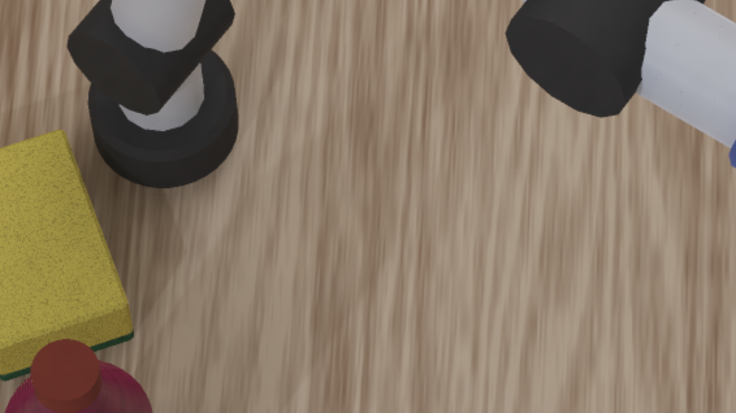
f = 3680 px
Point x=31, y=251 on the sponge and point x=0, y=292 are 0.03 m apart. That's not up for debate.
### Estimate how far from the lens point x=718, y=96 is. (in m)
roughly 1.6 m

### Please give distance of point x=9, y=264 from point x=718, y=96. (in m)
roughly 0.55 m

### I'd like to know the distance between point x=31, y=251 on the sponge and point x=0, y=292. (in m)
0.03 m

